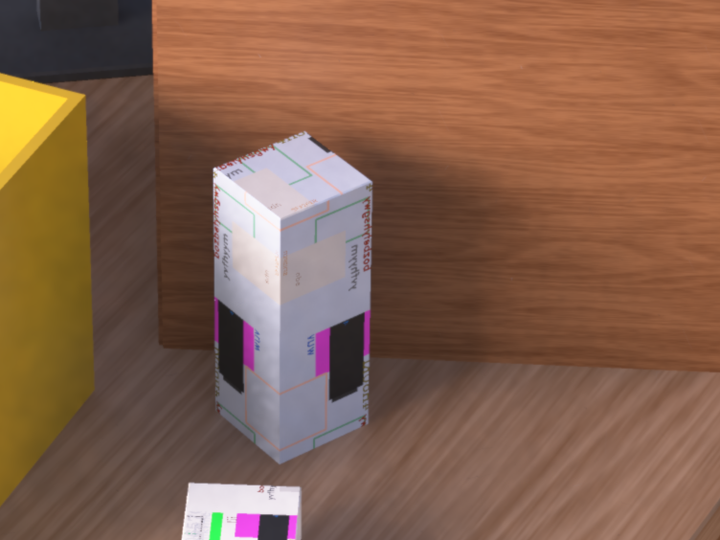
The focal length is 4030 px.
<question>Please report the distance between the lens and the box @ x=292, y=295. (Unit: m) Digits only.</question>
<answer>2.4</answer>
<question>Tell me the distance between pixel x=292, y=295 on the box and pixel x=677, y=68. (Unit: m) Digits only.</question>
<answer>0.27</answer>
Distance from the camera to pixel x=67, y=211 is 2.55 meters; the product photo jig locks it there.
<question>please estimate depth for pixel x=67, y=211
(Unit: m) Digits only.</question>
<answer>2.55</answer>
